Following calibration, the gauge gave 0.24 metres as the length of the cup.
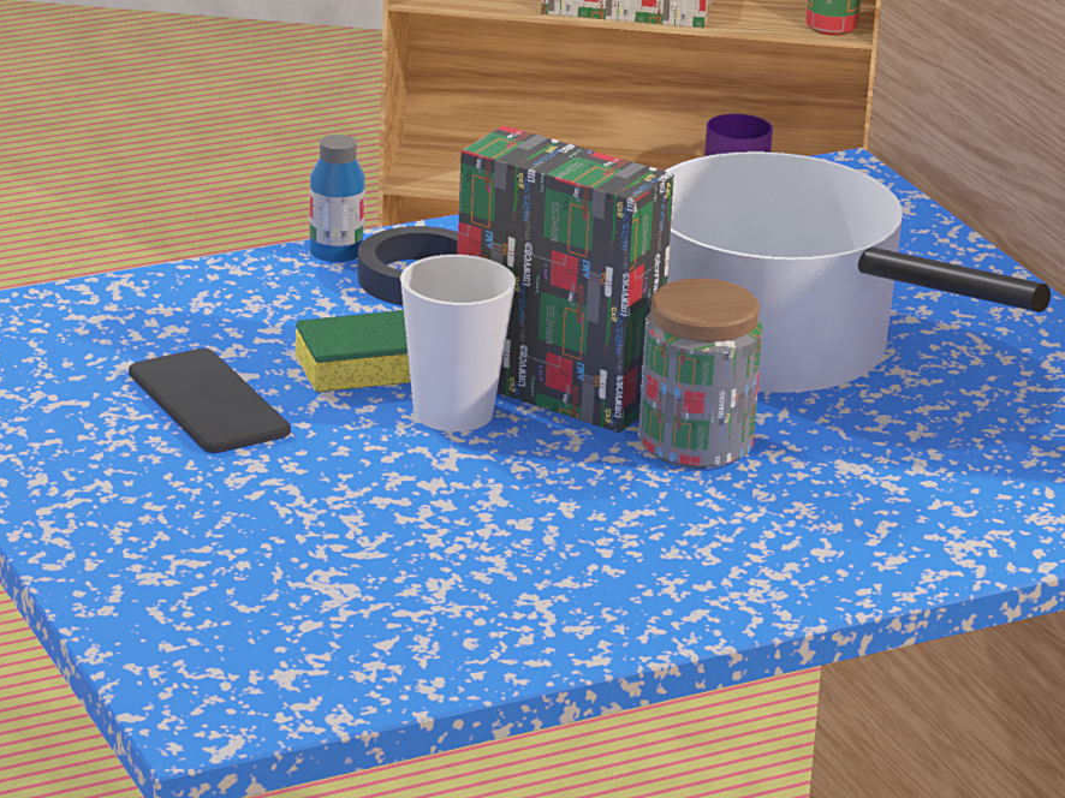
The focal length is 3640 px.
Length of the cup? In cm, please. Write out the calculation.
Physical span: about 24.0 cm (your figure)
No estimate is needed, so the answer is 24.0 cm.
